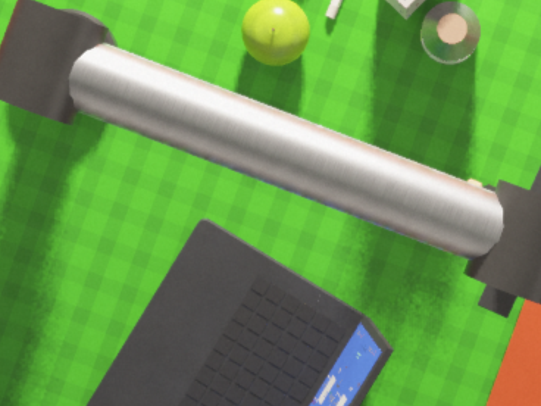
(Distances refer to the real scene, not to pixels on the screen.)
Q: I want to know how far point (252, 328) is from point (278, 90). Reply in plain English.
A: About 0.26 meters, straight-line.
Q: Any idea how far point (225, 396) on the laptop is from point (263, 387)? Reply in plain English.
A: Approximately 0.04 meters.
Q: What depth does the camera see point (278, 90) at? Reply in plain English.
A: Maybe 2.24 meters.
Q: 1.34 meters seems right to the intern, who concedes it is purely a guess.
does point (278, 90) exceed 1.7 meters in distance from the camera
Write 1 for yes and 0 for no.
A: 1
